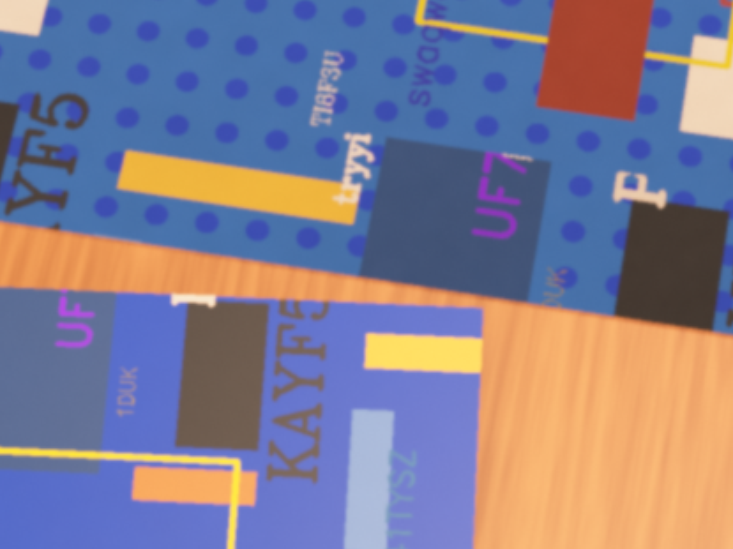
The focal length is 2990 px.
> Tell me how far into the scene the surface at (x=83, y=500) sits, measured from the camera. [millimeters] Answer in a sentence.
The distance between the lens and the surface at (x=83, y=500) is 735 mm.
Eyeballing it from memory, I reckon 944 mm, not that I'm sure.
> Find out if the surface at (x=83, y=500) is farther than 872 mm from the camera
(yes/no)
no
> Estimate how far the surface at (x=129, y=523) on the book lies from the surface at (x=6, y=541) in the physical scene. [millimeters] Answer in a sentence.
From the surface at (x=129, y=523) on the book to the surface at (x=6, y=541) it is 31 mm.
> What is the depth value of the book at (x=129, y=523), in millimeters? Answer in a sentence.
The camera sees the book at (x=129, y=523) at a depth of 732 mm.
